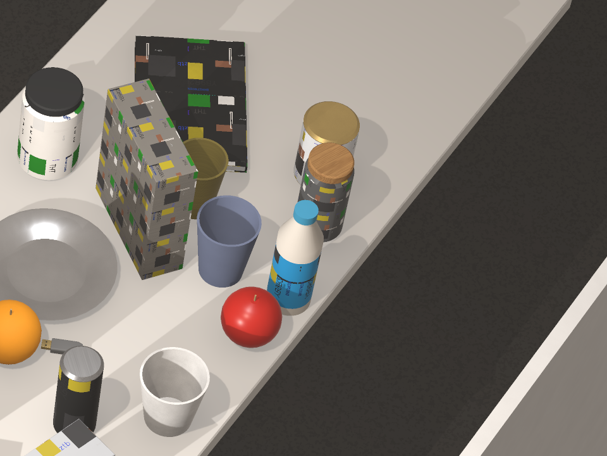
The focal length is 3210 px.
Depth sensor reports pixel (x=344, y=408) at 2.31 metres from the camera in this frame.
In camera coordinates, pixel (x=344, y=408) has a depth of 2.31 metres.
